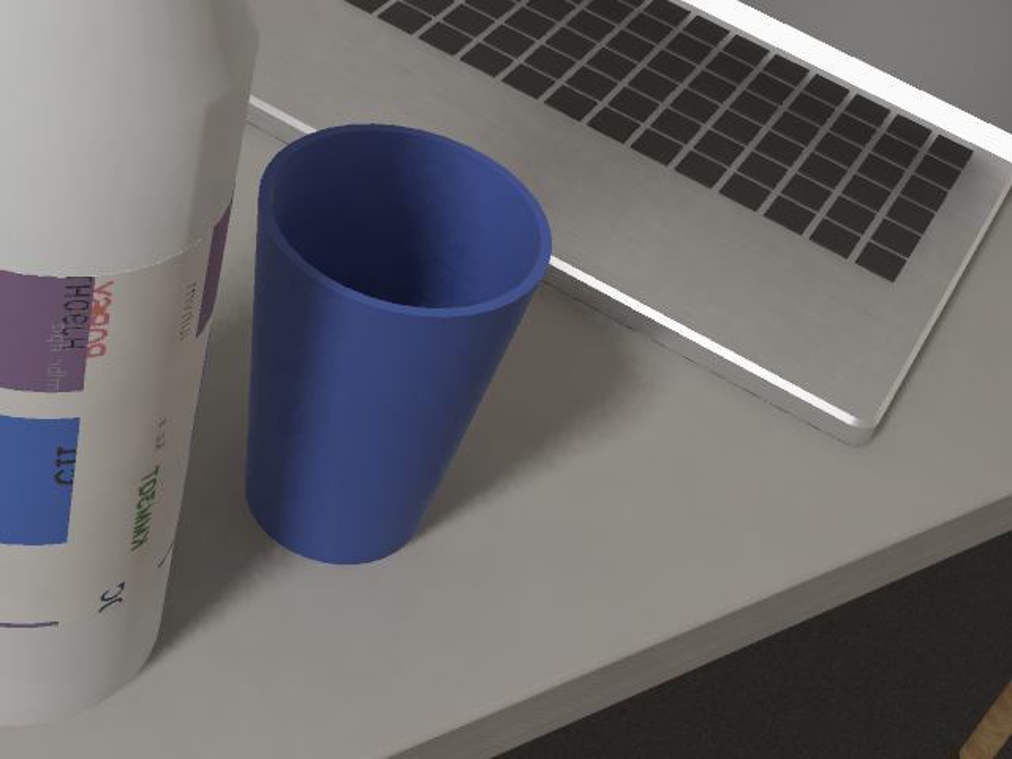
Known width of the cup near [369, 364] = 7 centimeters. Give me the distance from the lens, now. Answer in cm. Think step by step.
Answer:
Real size = 7.0 cm, as given
Edge pixels: (251, 339), (504, 350)
Apparent size = √((504 − 251)² + (350 − 339)²) = 253 px
Focal length ≈ 1740 px
Distance = focal length × real size / apparent size = 1740 × 7.0 / 253 = 48.1 cm
